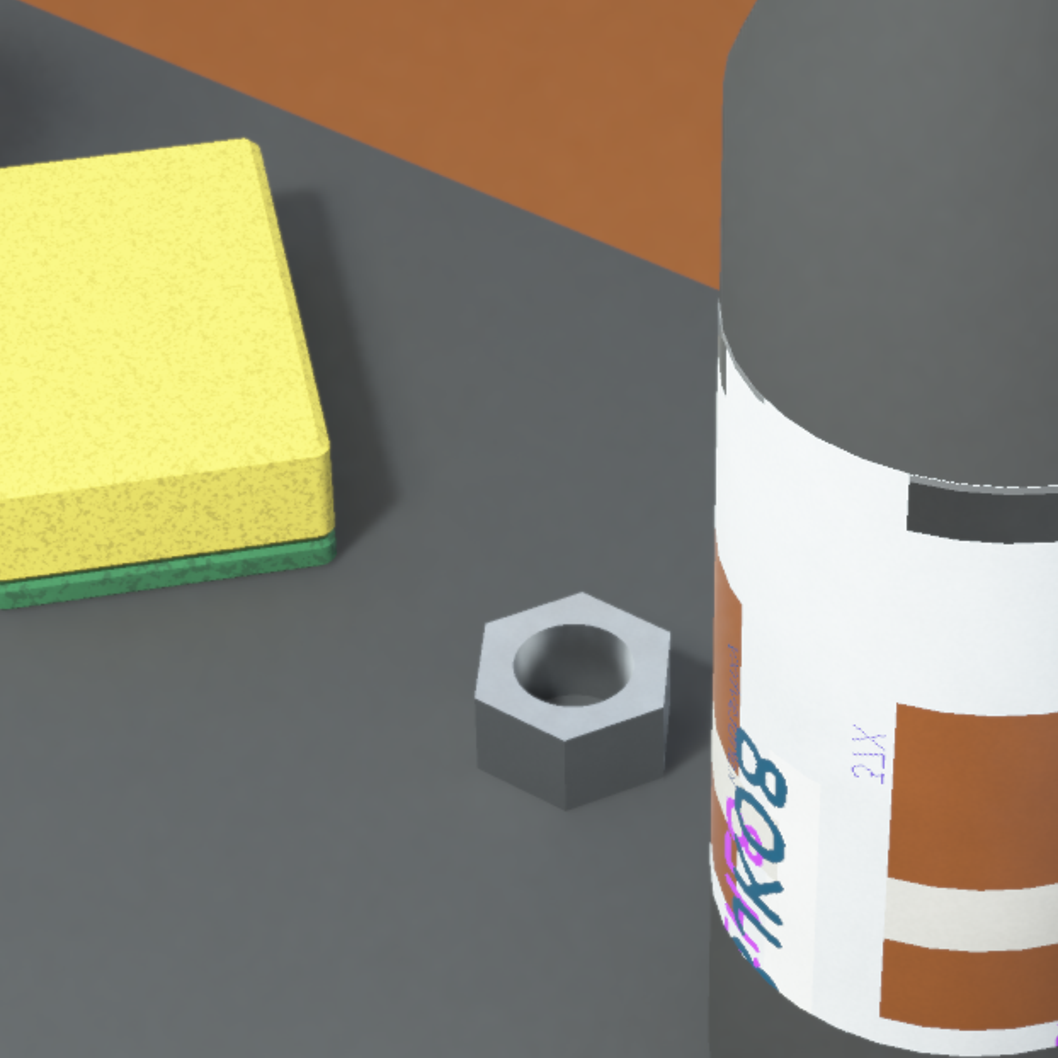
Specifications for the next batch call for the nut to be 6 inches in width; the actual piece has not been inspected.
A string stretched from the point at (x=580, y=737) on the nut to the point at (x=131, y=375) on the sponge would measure 4.6 inches.
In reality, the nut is 1.3 inches wide.
